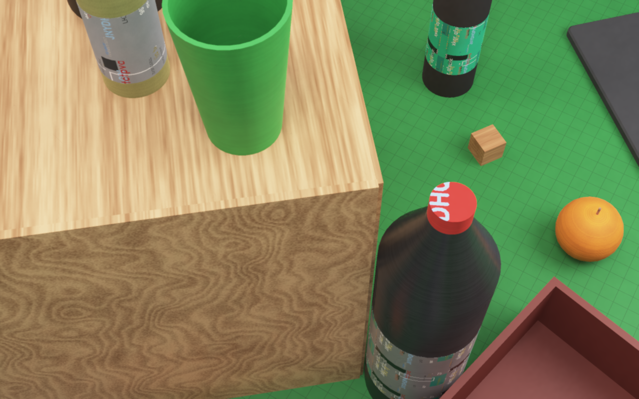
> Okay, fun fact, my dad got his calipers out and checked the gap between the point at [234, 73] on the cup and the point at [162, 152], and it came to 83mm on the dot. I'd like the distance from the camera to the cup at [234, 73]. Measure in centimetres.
36.1
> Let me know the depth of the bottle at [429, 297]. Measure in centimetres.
46
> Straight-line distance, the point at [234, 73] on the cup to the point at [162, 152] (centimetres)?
8.3
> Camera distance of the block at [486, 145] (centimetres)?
72.5
